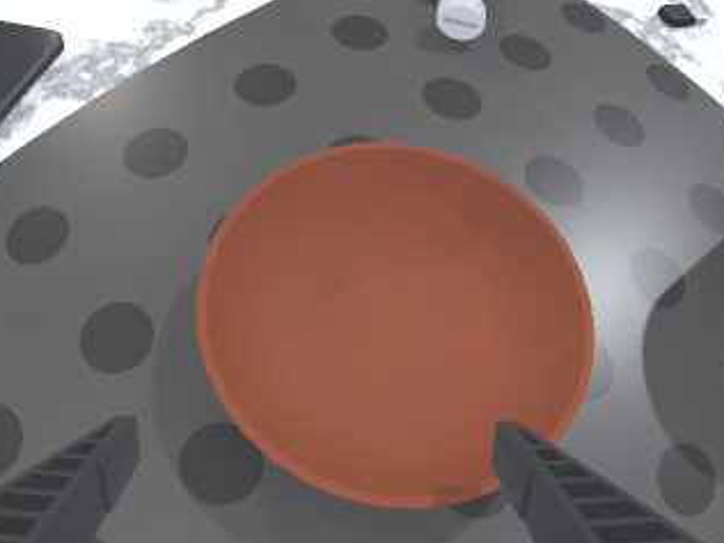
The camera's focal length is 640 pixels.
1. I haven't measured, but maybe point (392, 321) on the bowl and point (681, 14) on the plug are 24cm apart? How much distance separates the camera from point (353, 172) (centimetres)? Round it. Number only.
22
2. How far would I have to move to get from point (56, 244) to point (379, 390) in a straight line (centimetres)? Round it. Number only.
13
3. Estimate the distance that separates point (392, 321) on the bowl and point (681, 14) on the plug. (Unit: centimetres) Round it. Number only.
27
